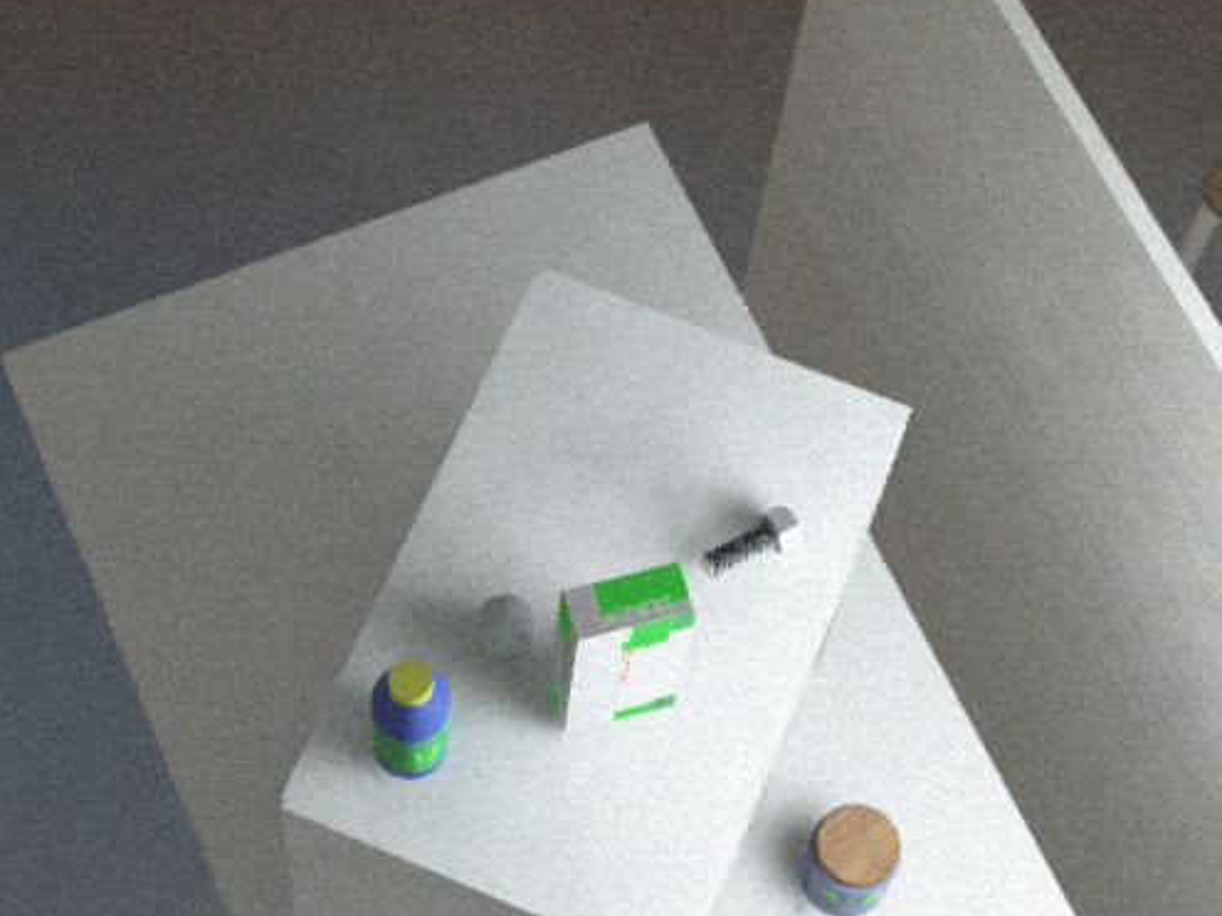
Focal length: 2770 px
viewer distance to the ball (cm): 200
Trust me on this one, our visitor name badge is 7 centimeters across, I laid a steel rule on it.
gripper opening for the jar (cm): 8
